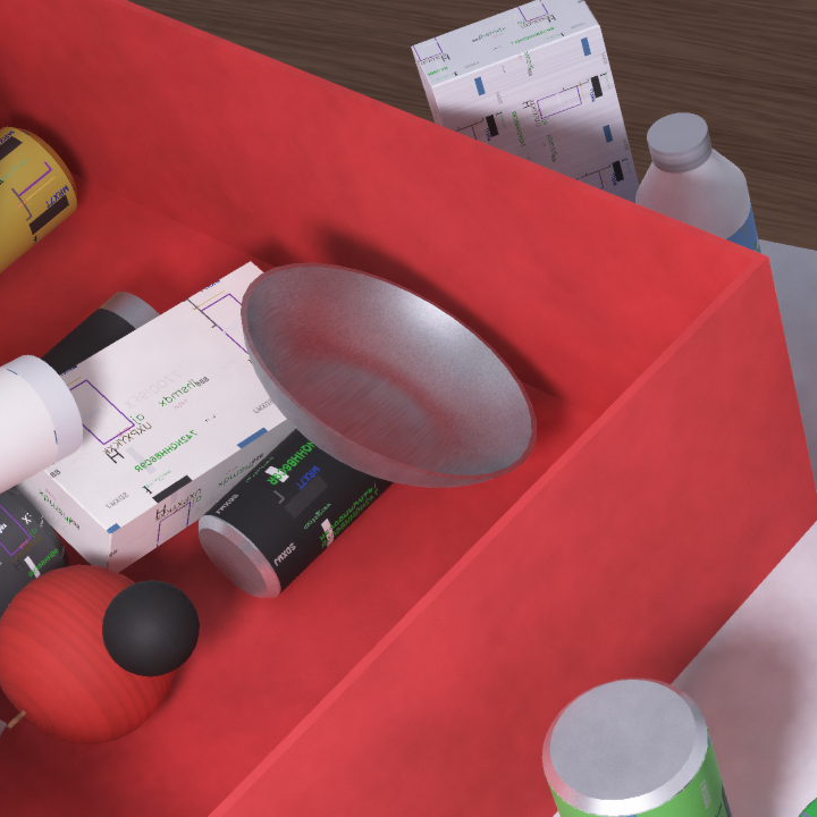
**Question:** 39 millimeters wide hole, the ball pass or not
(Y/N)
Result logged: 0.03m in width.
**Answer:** Y.

